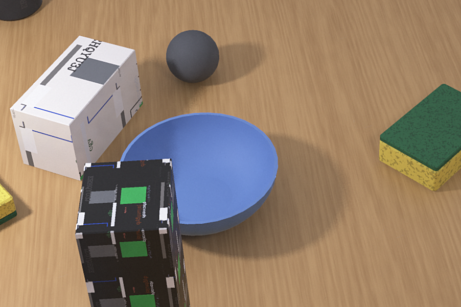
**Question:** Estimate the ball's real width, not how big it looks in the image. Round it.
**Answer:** 2 inches

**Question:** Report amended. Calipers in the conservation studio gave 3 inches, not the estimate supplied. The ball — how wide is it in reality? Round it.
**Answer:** 3 inches

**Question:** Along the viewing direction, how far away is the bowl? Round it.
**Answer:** 56 inches

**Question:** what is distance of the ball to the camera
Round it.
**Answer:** 60 inches

